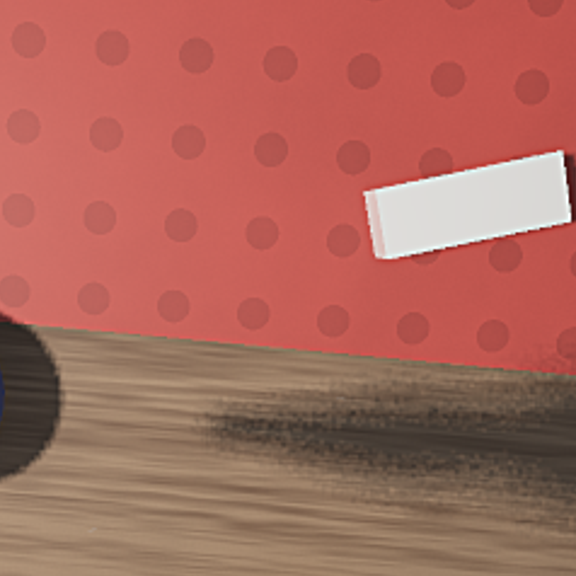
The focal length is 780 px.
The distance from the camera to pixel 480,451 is 0.239 meters.
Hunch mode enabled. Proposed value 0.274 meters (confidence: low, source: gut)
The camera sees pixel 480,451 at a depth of 0.239 meters.
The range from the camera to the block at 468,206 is 0.216 meters.
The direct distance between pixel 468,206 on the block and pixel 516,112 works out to 0.034 meters.
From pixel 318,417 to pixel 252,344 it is 0.029 meters.
